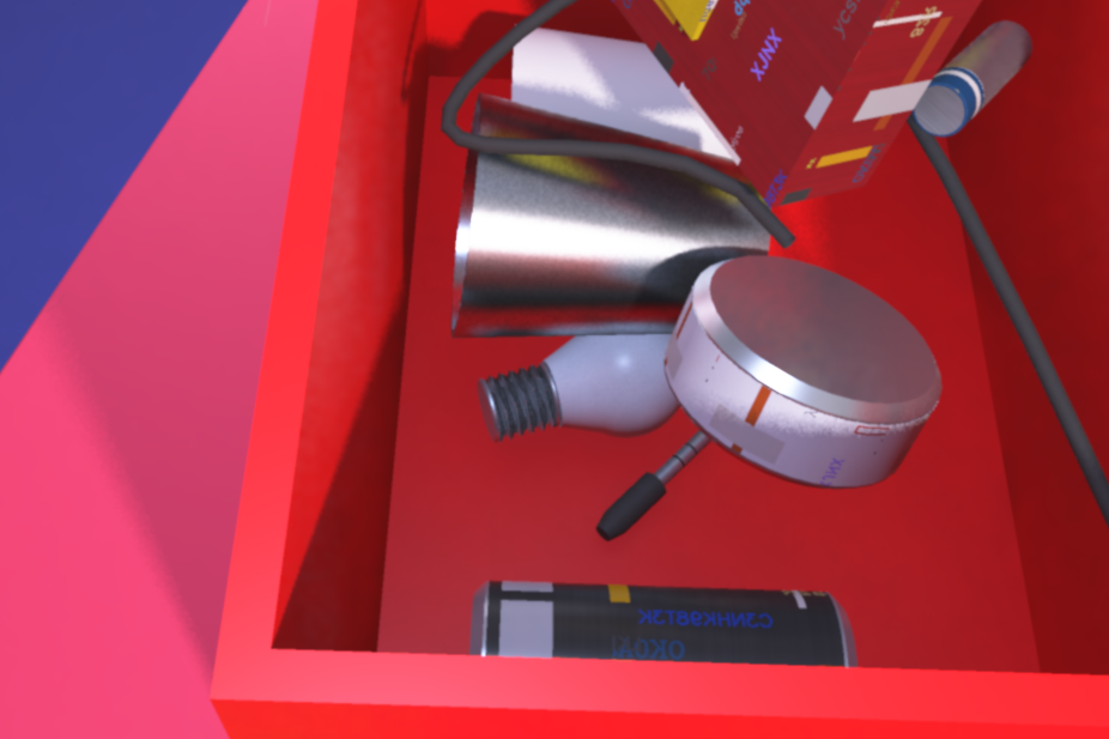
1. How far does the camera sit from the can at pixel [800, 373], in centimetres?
41.7 centimetres
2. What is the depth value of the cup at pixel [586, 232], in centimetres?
46.7 centimetres
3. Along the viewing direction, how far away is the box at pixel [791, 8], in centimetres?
40 centimetres
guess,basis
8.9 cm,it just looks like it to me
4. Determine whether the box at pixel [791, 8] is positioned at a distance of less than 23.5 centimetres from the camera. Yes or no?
No
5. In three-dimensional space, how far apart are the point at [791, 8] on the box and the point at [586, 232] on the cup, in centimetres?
10.5 centimetres
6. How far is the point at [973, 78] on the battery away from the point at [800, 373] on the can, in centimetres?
11.7 centimetres
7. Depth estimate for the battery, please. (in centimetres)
45.1 centimetres
